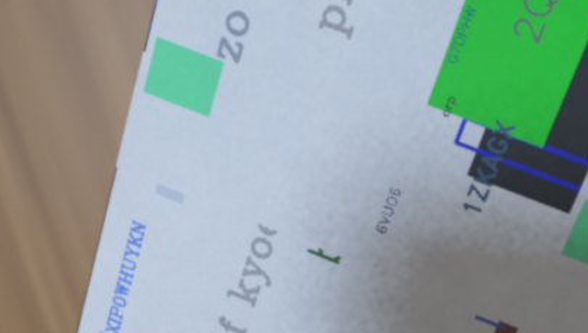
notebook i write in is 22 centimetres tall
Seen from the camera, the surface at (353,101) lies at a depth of 12.3 centimetres.
